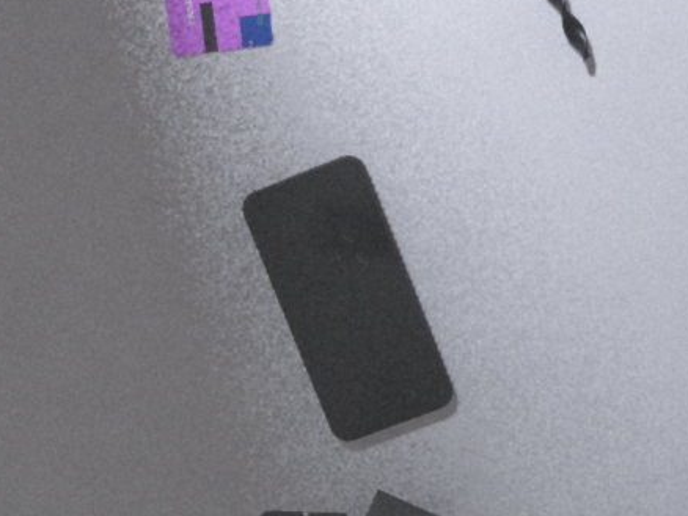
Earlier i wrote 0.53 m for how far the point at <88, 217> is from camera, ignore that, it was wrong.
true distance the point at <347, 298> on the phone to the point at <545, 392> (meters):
0.117
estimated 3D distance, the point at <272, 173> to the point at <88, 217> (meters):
0.103
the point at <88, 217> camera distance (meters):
0.392
